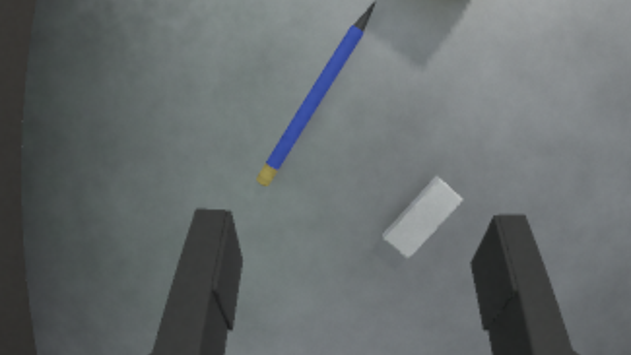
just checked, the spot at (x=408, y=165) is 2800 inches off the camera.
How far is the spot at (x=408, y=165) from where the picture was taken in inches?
It looks closer to 11.4 inches, so I'd double-check that 2800 inches.

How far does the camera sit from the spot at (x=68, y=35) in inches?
Estimated at 11.8 inches.

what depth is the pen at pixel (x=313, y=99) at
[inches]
It's about 11 inches away.

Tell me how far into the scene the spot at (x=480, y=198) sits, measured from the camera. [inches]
The depth is 11.4 inches.

